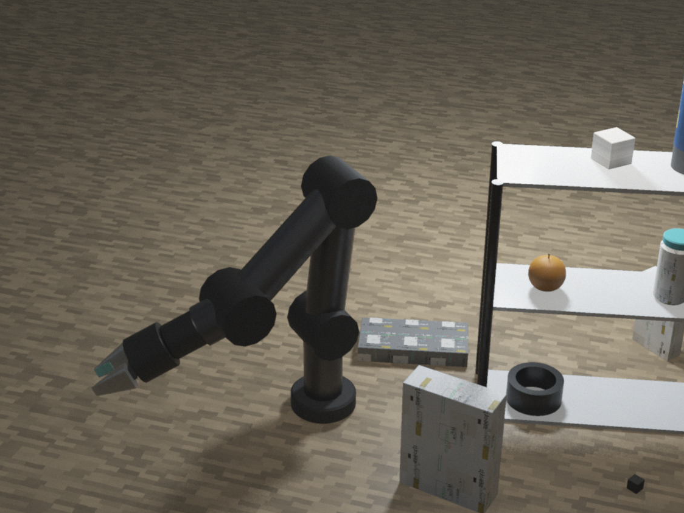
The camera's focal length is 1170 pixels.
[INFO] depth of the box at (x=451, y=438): 1.91 metres
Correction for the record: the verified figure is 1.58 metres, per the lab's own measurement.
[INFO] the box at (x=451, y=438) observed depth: 1.58 metres
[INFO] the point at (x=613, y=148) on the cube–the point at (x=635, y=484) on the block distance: 0.47 metres
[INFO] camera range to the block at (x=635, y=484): 1.64 metres
